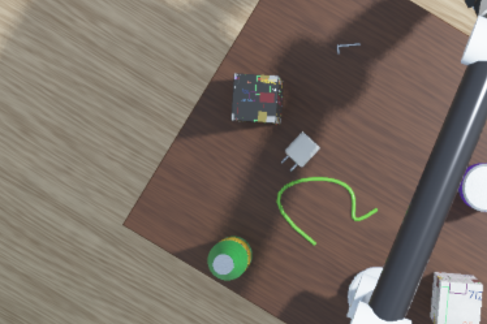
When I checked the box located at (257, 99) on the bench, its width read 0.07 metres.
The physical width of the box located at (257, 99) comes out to 0.07 metres.
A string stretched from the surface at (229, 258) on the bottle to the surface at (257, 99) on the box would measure 0.23 metres.
